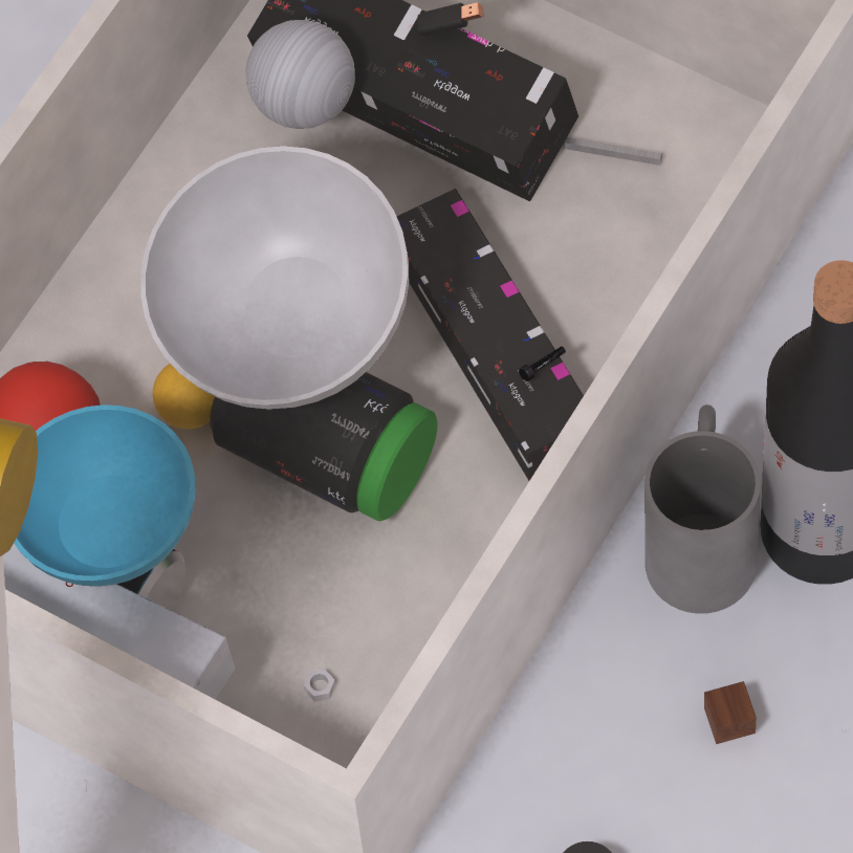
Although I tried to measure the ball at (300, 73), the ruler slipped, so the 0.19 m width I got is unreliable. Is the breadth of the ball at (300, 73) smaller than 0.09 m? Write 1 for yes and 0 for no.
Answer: 1
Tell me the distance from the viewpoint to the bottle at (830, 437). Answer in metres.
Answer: Roughly 2.5 m.
